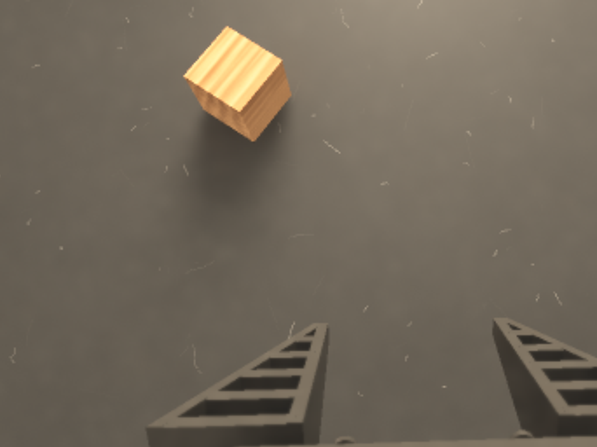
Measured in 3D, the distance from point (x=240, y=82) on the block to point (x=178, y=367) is 0.138 m.
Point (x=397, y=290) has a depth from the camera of 0.272 m.
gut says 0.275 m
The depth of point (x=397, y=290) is 0.272 m.
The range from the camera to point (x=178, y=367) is 0.276 m.
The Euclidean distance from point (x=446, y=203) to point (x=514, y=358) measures 0.149 m.
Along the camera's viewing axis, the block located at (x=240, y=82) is 0.277 m out.
